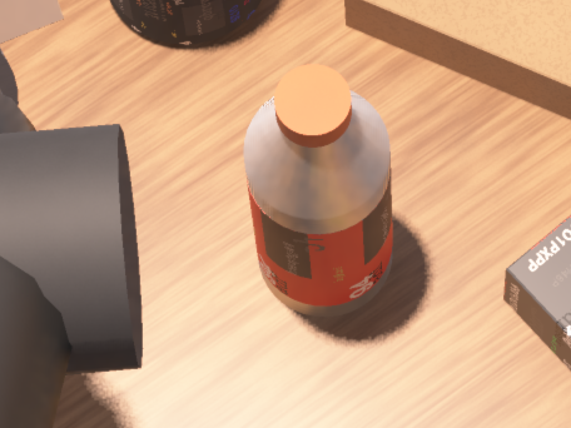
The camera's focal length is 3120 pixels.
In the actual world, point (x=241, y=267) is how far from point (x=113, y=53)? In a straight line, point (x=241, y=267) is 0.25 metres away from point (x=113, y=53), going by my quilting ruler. 0.25 metres
